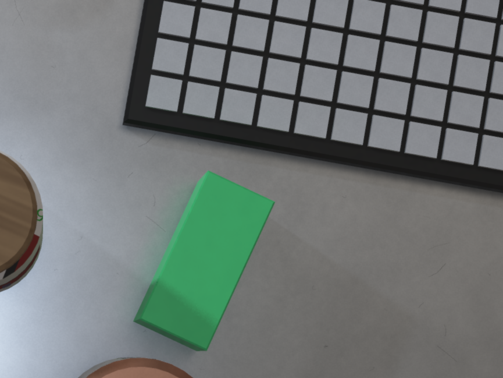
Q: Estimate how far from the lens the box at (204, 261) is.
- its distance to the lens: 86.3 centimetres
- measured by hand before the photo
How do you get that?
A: Distance ≈ 86.3 cm (as stated)
Answer: 86.3 cm
